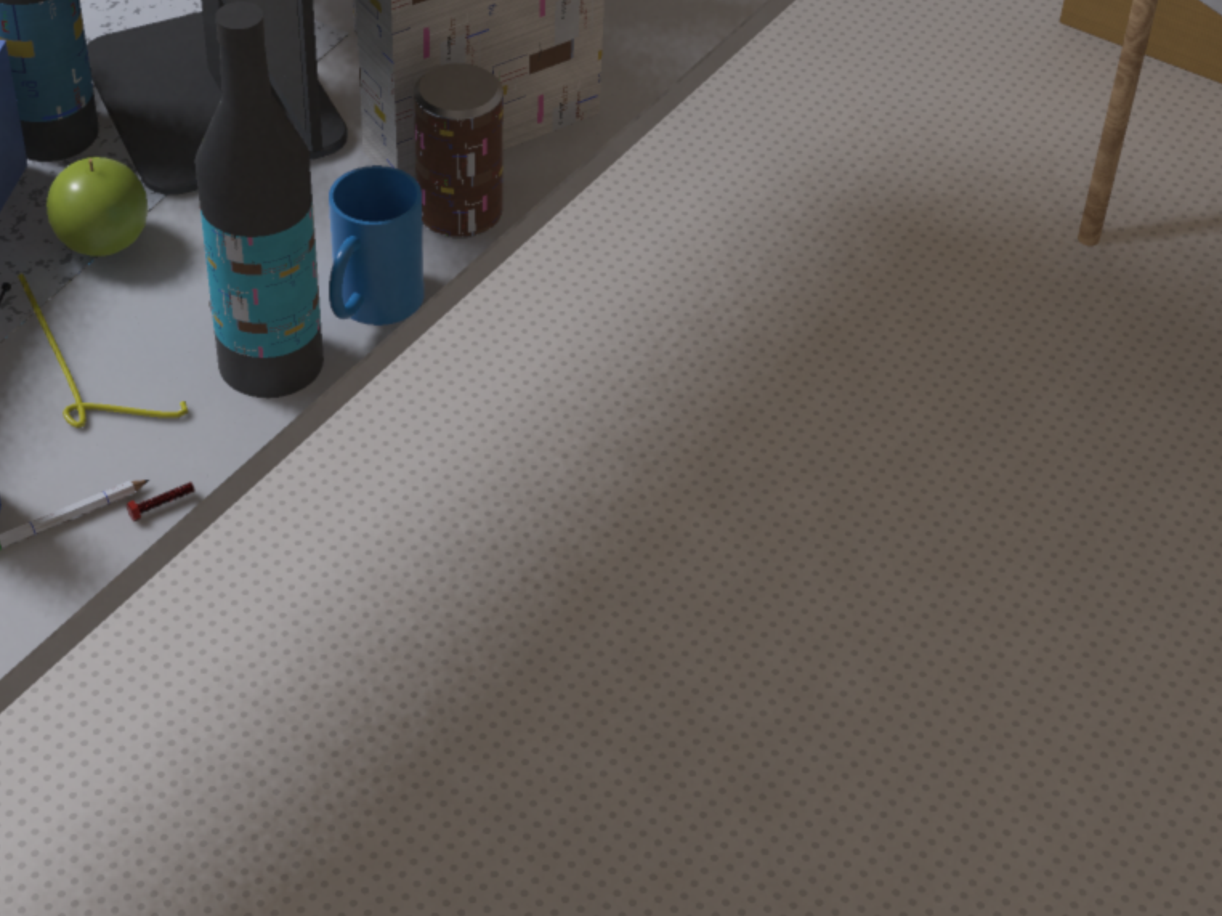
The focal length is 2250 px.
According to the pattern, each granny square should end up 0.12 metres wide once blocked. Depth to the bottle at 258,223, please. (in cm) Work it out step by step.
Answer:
Real size ~ 7.3 cm
Endpoints: (201, 203), (312, 195)
Apparent size = sqrt((312 - 201)**2 + (203 - 195)**2) = 111 px
Depth = focal length * real size / apparent size = 2250 * 7.3 / 111 = 148.0 cm
